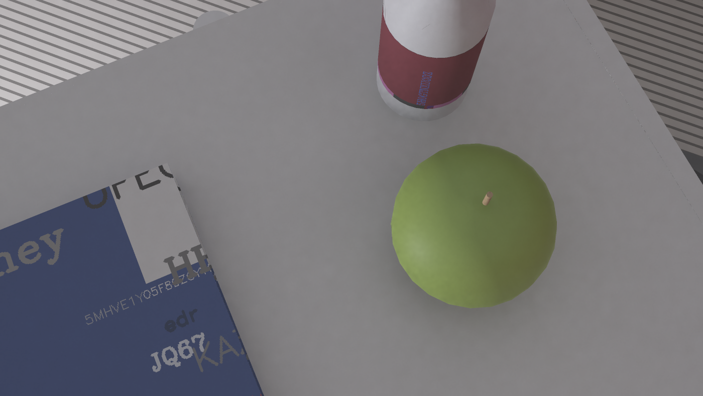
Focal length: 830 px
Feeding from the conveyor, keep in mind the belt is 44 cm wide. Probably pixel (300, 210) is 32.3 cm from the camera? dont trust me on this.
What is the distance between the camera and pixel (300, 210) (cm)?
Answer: The z-distance from the camera to pixel (300, 210) is 40 cm.
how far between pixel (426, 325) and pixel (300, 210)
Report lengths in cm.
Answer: Between pixel (426, 325) and pixel (300, 210), the distance is 8.1 cm.
